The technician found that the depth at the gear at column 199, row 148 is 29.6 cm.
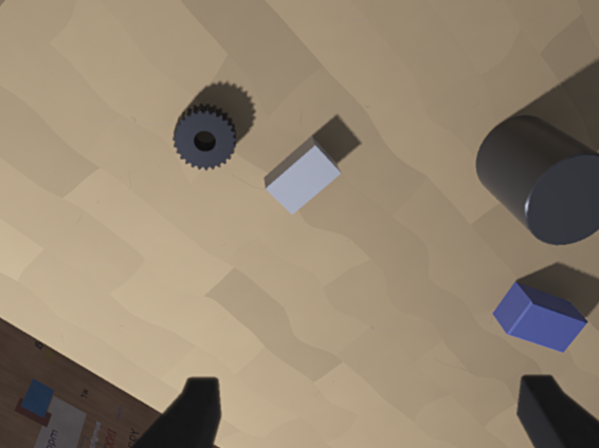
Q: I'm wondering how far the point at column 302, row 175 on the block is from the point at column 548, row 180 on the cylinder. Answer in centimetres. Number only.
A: 12.7
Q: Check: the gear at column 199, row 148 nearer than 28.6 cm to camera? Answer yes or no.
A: no
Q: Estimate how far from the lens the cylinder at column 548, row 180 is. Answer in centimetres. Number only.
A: 26.7
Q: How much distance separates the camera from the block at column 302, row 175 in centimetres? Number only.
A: 30.5
